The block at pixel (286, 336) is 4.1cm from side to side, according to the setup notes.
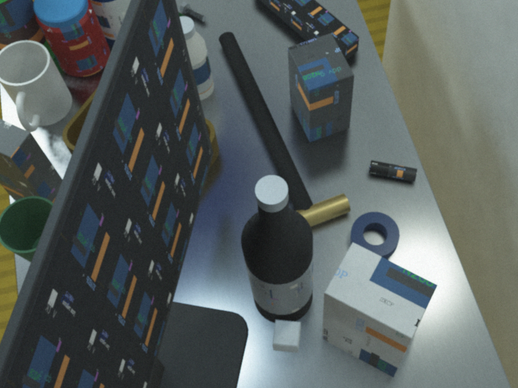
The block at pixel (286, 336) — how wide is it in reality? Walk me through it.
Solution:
True size ≈ 4.1 cm (as stated)
Answer: 4.1 cm
